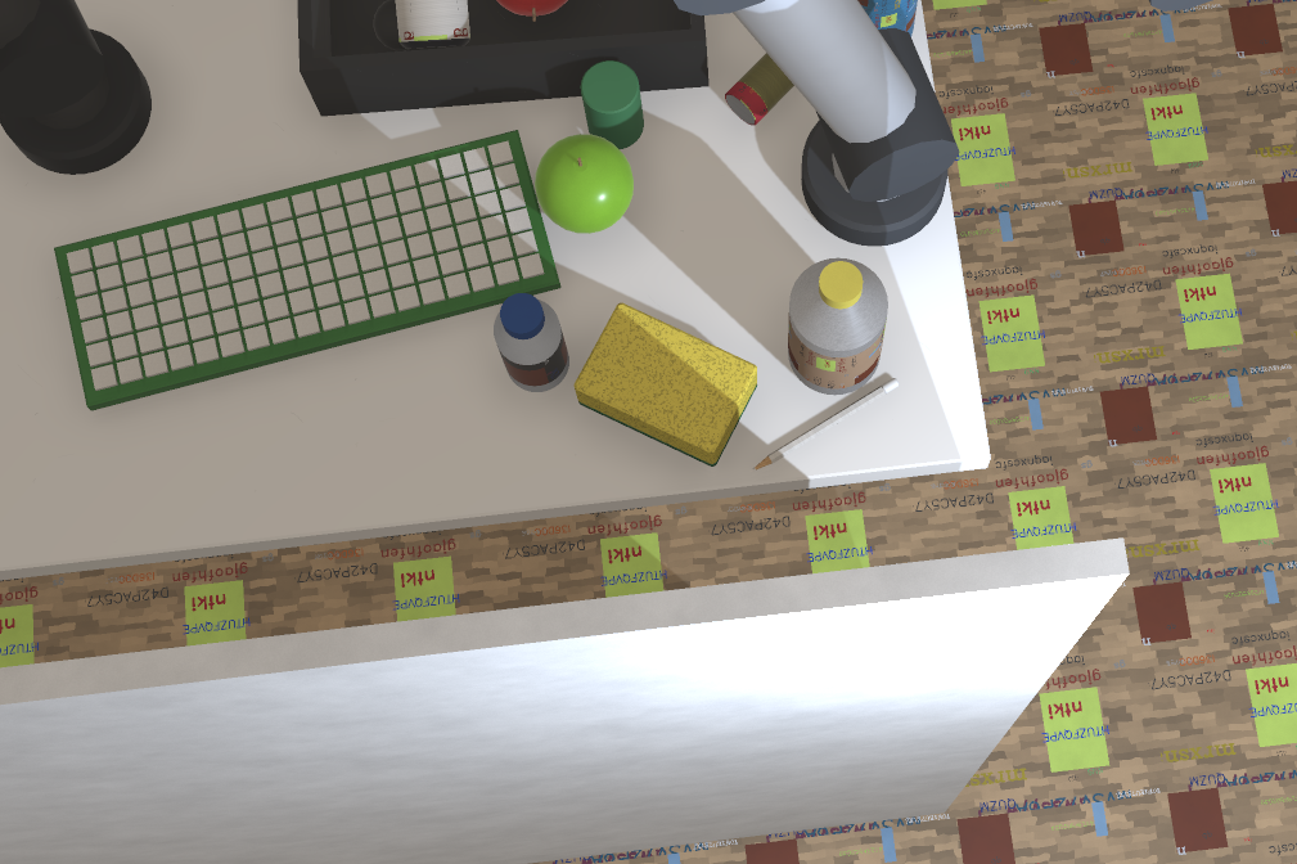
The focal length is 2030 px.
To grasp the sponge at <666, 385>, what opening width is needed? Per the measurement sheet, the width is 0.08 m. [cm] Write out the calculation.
Real size ~ 8.0 cm, as given
Answer: 8.0 cm
